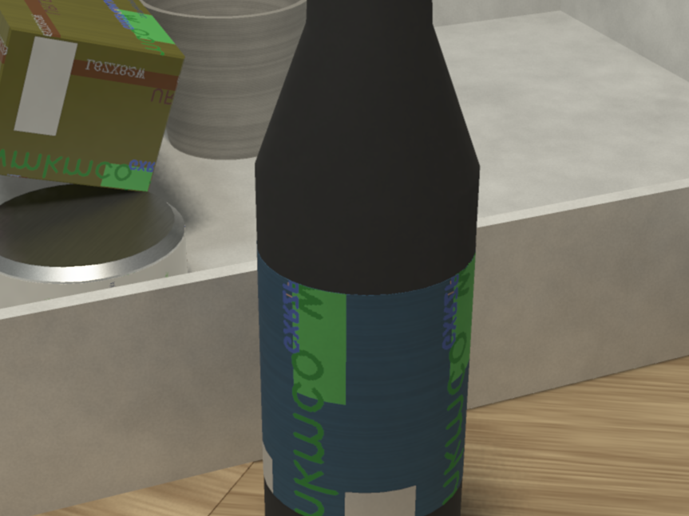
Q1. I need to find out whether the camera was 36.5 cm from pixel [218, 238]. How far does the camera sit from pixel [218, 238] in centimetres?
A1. 63 cm

